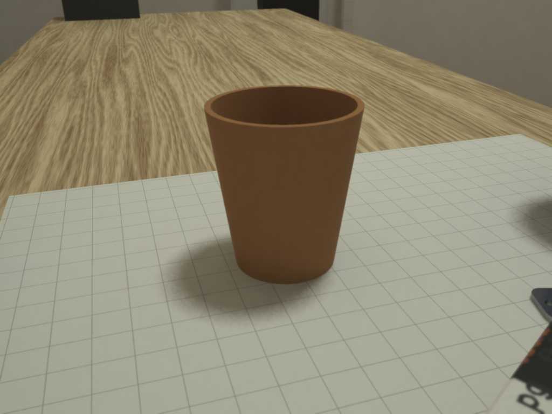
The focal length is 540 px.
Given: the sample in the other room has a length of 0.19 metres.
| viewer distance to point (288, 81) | 0.653 metres |
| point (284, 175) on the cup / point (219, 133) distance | 0.033 metres |
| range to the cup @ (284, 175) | 0.225 metres |
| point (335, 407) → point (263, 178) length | 0.094 metres |
